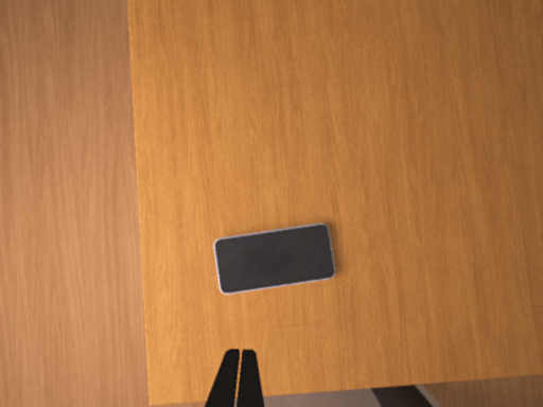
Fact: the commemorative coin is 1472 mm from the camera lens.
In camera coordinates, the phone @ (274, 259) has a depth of 384 mm.
